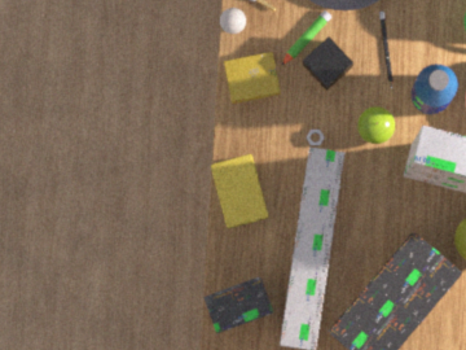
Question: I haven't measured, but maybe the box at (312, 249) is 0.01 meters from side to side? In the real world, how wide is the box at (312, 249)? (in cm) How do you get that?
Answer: Distance from the camera ~ 263.6 cm
Edge pixels: (296, 246), (329, 251)
Apparent span = sqrt((329 - 296)**2 + (251 - 246)**2) = 33 px
Focal length ~ 1730 px
True span = distance from the camera * apparent span / focal length = 263.6 * 33 / 1730 = 5.0 cm
